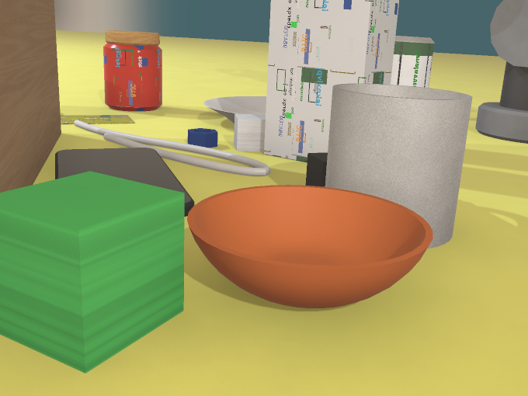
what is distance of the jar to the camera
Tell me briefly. 662 mm from the camera.
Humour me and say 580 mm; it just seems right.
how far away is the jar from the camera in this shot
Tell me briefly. Looks like 662 mm.
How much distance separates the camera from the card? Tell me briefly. Maybe 608 mm.
